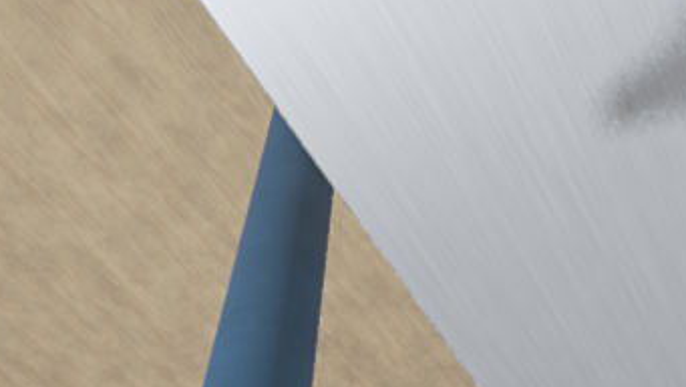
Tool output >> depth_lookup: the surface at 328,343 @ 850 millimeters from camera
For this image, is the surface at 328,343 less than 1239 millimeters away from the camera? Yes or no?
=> Yes.
